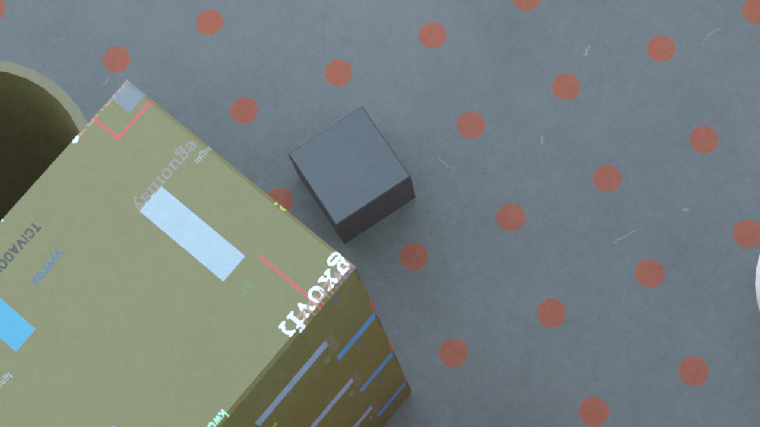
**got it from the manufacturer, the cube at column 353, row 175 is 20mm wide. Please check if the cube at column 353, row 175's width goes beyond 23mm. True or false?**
False

